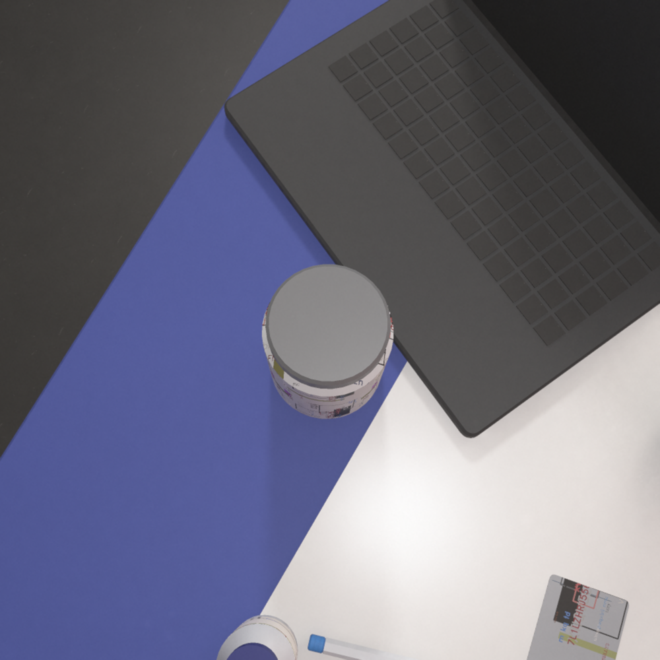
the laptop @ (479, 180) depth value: 24 inches
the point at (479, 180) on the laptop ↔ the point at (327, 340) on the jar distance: 8 inches
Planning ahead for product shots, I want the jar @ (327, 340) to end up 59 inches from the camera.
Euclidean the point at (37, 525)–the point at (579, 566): 14 inches
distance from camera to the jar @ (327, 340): 19 inches
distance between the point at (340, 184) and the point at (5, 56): 48 inches
